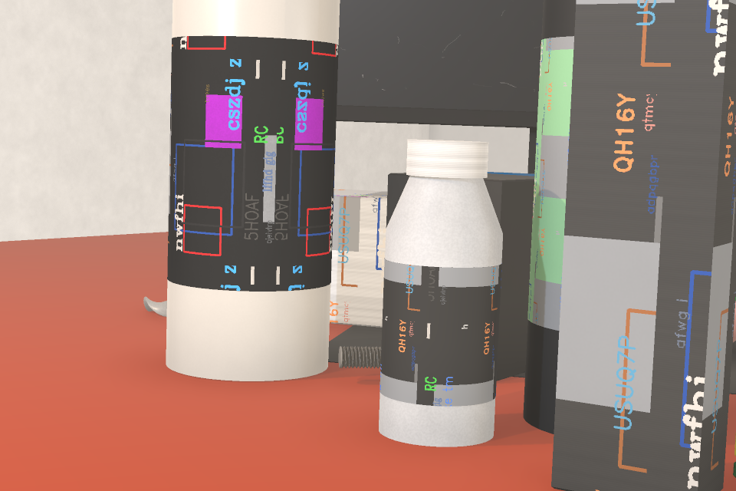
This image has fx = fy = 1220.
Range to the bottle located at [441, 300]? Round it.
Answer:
44 centimeters.
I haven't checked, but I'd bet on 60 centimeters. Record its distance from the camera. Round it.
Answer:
44 centimeters.
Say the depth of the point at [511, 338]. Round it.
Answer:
57 centimeters.
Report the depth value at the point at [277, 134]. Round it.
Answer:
53 centimeters.
